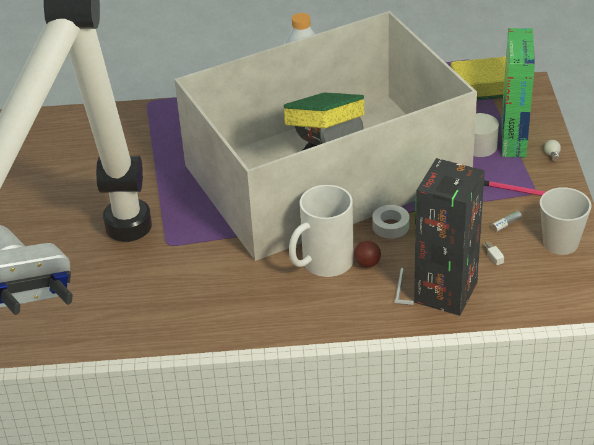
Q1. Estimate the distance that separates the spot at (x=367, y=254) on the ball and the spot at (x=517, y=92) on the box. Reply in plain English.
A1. approx 0.36 metres

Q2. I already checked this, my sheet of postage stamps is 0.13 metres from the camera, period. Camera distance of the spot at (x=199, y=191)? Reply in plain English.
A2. Somewhere near 2.09 metres.

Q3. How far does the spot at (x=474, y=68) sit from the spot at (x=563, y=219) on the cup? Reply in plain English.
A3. Estimated: 0.45 metres.

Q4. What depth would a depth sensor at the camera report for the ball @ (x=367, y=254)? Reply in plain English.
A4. I'd say 1.91 metres.

